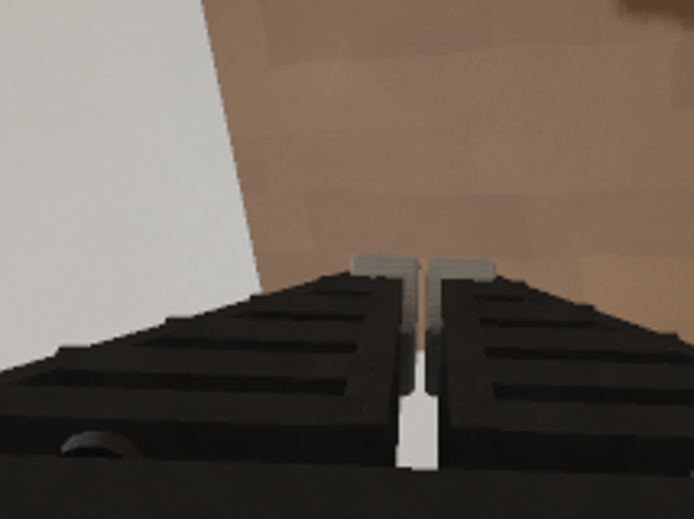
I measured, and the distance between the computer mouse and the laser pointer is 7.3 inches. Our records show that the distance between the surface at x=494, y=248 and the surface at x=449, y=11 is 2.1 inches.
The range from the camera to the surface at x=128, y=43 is 8.4 inches.
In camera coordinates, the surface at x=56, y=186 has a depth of 9.4 inches.
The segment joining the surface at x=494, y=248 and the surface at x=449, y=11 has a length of 2.1 inches.
